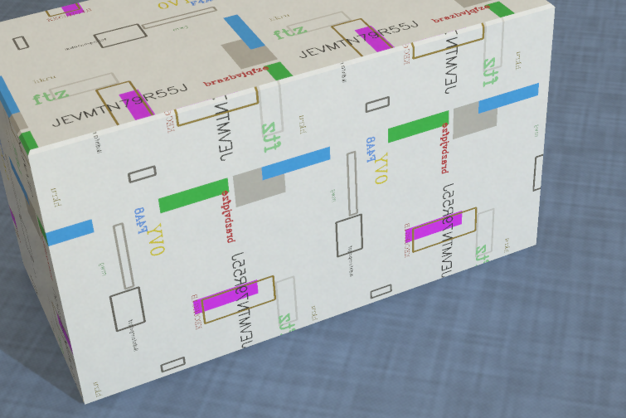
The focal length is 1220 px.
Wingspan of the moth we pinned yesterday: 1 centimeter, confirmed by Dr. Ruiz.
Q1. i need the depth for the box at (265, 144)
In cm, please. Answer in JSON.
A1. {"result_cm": 28.6}

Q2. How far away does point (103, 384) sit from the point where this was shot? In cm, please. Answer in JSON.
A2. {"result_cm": 30.5}

